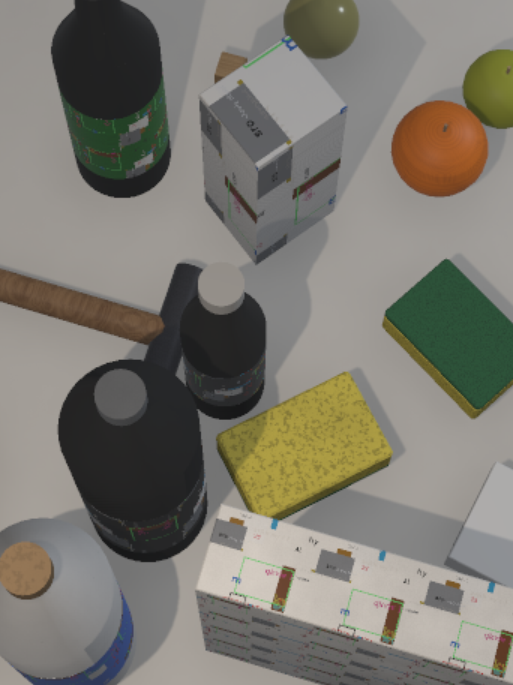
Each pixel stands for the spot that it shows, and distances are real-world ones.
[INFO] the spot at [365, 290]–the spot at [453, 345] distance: 9cm
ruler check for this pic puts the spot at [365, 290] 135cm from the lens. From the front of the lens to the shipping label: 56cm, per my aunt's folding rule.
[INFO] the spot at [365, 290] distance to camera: 135cm
